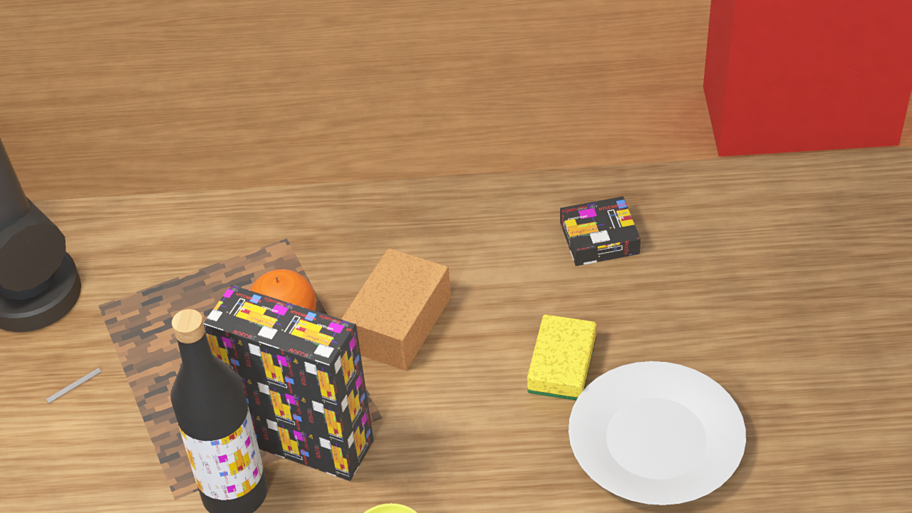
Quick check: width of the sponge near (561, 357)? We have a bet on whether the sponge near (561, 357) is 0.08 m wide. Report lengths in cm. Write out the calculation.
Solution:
Depth ≈ 180.1 cm
Edge pixels: (534, 351), (589, 363)
Size in the image = √((589 - 534)² + (363 - 351)²) = 56 px
Focal length ≈ 1520 px
Physical size = depth × size in the image / focal length = 180.1 × 56 / 1520 = 6.6 cm
